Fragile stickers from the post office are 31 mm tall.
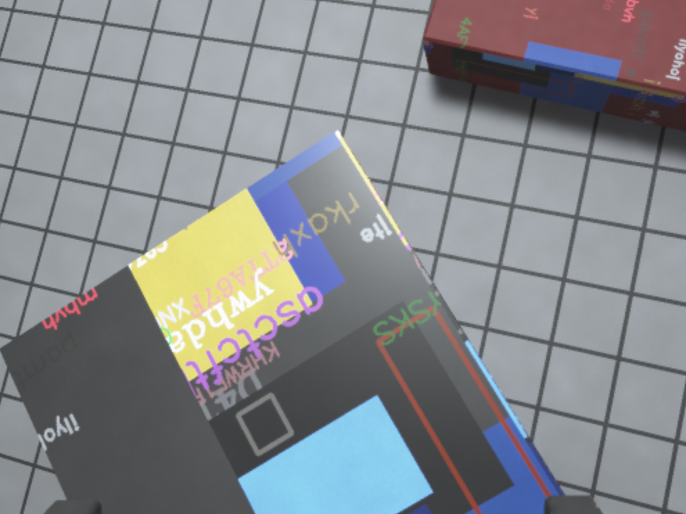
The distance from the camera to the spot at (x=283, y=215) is 192 mm.
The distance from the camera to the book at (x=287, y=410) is 184 mm.
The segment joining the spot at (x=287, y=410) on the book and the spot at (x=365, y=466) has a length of 26 mm.
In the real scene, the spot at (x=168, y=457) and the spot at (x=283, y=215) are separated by 77 mm, point to point.
